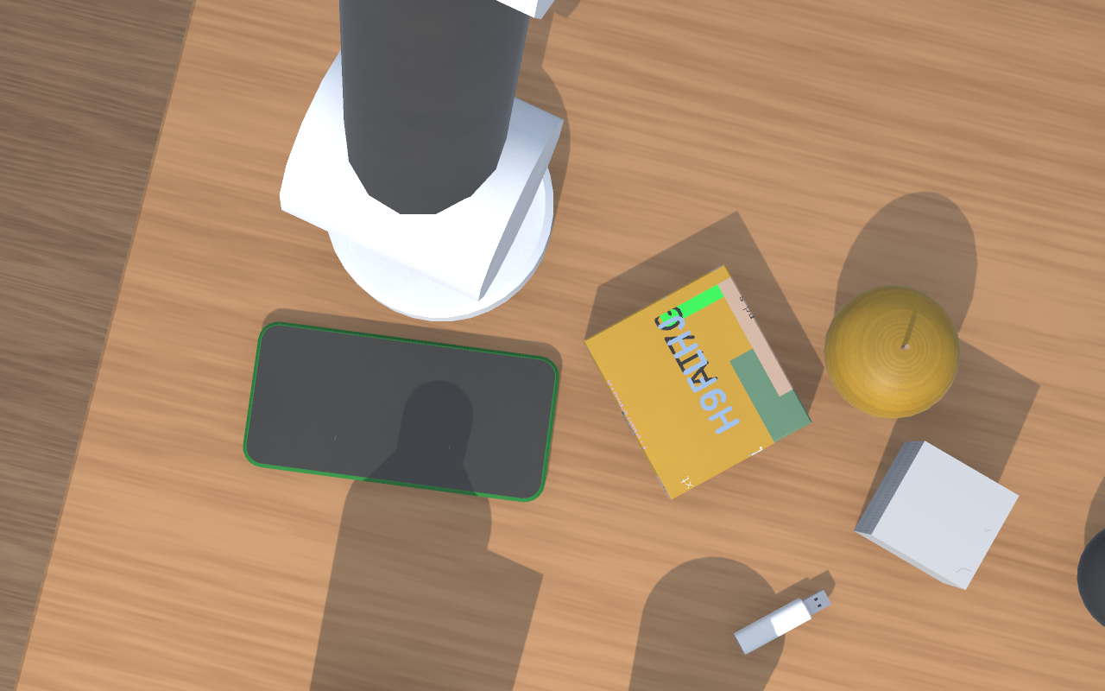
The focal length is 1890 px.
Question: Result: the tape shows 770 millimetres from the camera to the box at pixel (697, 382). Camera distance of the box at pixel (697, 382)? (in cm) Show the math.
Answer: Distance ≈ 77.0 cm (your figure)
Answer: 77.0 cm
